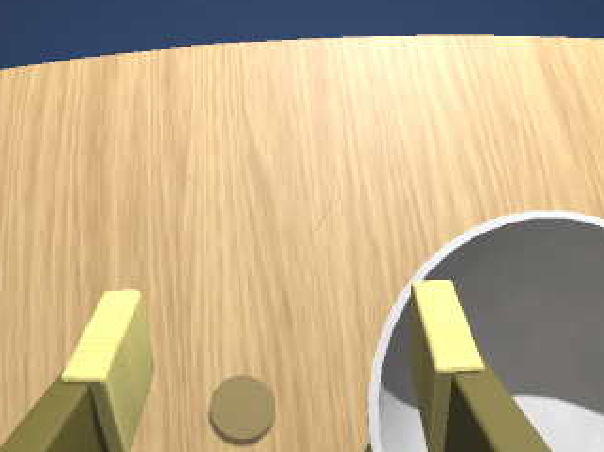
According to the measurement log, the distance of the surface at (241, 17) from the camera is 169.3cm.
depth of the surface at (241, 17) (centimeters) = 169.3
